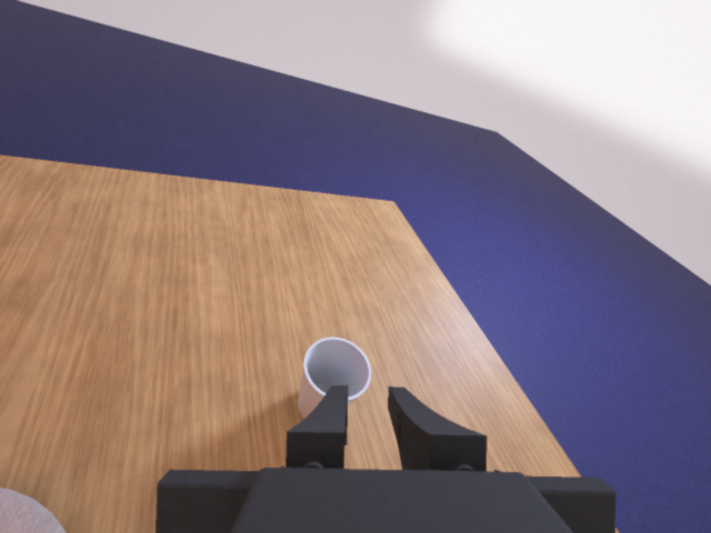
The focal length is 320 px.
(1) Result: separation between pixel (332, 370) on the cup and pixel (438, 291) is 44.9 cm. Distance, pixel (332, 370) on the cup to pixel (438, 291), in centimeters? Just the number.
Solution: 44.9
